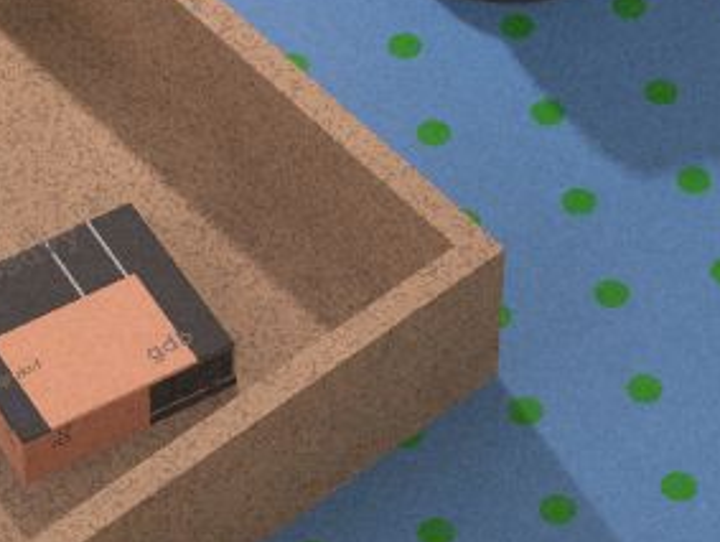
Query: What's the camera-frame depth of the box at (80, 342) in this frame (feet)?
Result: 5.6 ft
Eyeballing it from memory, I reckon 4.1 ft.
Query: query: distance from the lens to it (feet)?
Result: 5.6 ft
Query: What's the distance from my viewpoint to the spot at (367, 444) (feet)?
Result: 5.6 ft
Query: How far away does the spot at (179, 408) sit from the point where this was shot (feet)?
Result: 5.7 ft
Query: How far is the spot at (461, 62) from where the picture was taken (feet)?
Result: 6 ft
